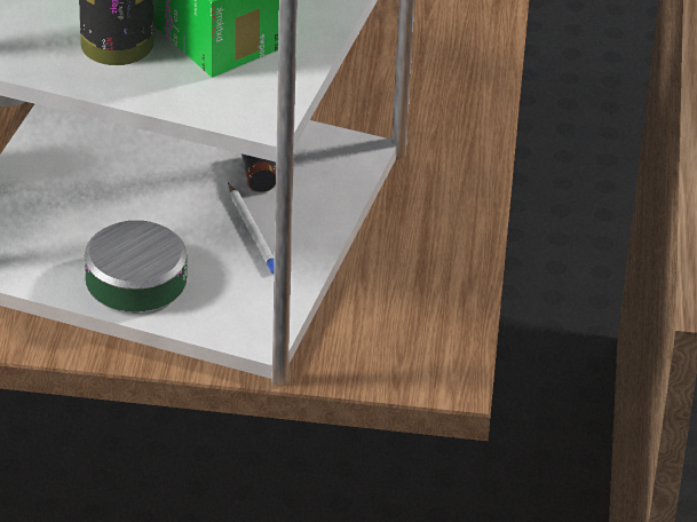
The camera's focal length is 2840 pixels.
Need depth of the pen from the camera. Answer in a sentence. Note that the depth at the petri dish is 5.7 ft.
The range from the camera to the pen is 7.9 ft.
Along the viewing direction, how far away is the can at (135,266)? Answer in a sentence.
Seen from the camera, the can at (135,266) lies at a depth of 7.7 ft.
